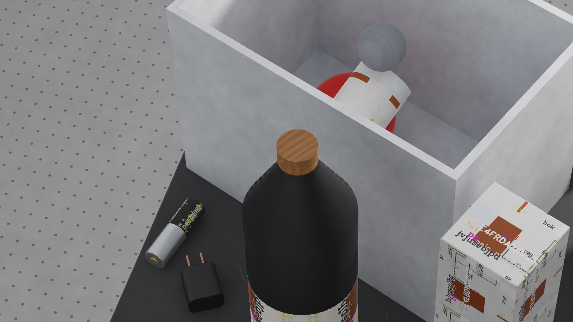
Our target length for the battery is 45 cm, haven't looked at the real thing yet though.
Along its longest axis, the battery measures 7 cm.
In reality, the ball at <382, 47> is 4 cm wide.
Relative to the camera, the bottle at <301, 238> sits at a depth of 119 cm.
